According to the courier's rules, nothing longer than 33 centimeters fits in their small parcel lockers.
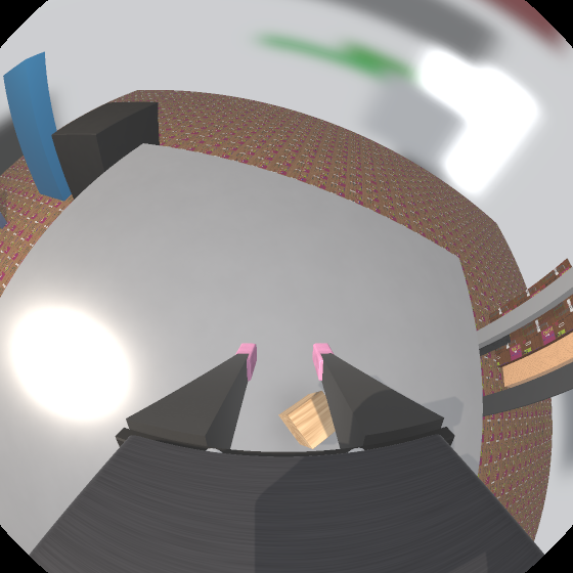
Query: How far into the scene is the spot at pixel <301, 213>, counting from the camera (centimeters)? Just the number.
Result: 38.2
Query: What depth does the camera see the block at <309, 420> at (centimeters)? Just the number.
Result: 18.3
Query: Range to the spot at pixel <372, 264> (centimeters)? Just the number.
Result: 36.2
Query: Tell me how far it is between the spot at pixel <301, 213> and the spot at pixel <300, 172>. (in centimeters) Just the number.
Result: 203.3
